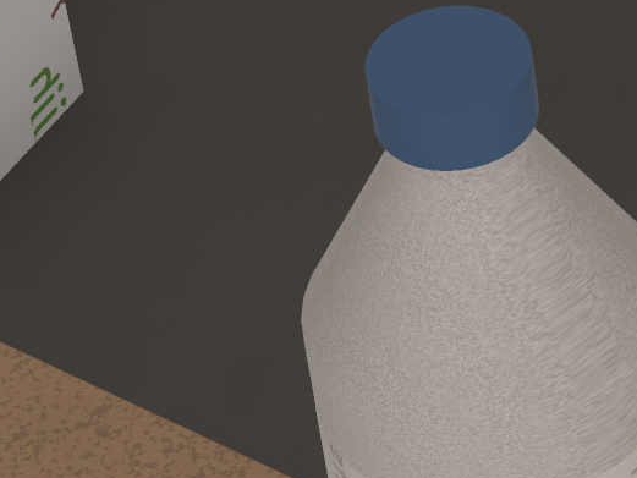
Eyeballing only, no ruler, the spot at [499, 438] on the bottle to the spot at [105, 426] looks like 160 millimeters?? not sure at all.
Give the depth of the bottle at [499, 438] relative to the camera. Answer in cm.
97.6
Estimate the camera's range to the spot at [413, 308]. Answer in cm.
97.2
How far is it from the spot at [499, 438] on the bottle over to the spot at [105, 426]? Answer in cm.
15.8
